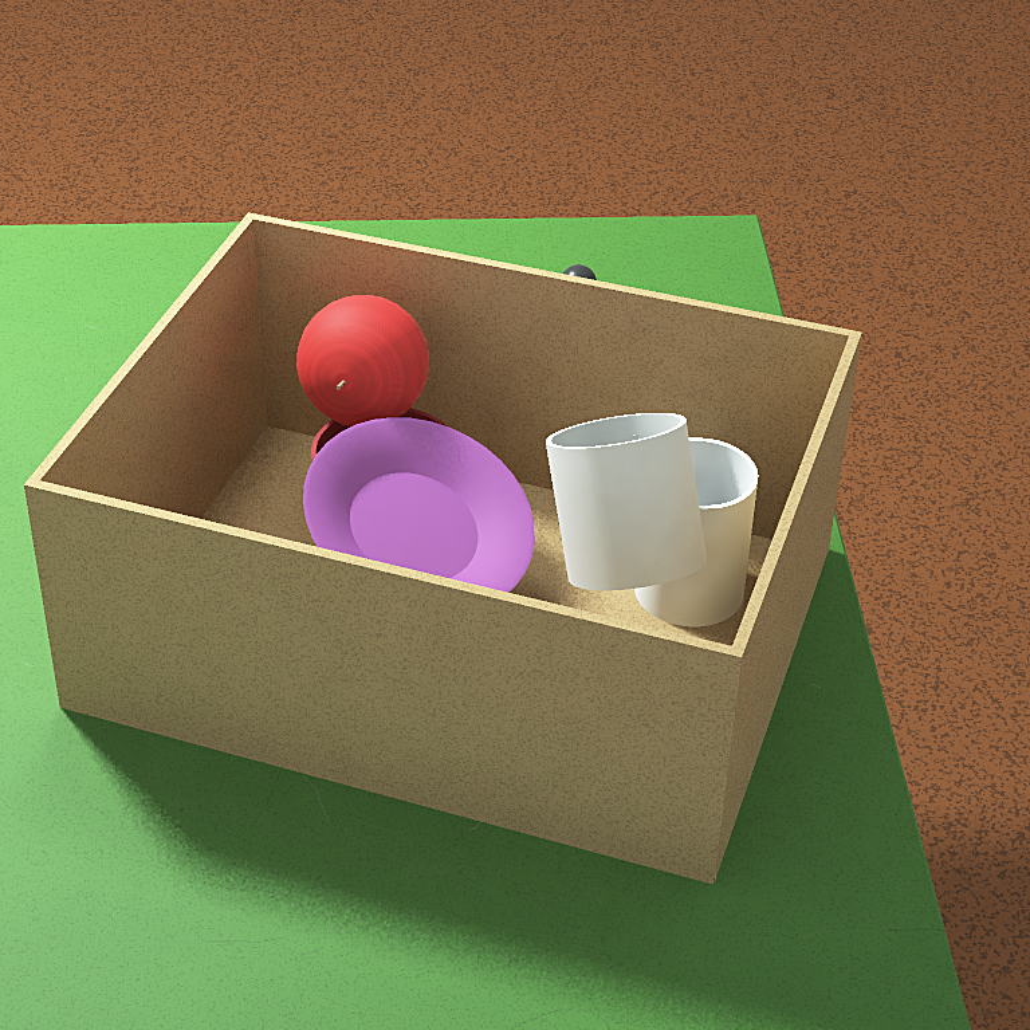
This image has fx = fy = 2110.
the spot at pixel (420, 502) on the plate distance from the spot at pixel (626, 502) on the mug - 16.8 cm.
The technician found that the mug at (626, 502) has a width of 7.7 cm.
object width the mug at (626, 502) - 7.7 cm.
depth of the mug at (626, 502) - 115.2 cm.
